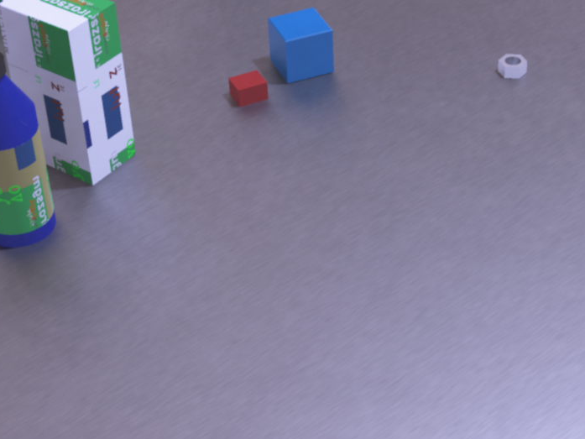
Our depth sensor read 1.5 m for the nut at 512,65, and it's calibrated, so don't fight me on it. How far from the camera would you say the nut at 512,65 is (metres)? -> 1.5 m
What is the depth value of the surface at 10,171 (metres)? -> 1.27 m
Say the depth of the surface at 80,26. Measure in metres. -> 1.3 m
